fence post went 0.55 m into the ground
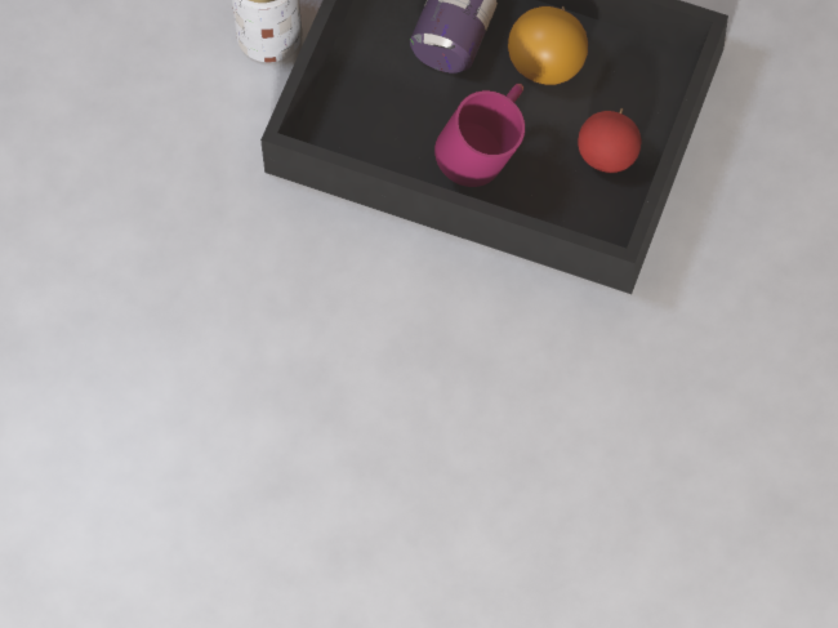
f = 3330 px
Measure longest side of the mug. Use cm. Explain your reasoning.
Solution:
Depth ≈ 337.5 cm
Endpoints: (449, 178), (520, 83)
Size in the image = √((520 - 449)² + (178 - 83)²) = 119 px
Actual size = depth × size in the image / focal length = 337.5 × 119 / 3330 = 12.1 cm
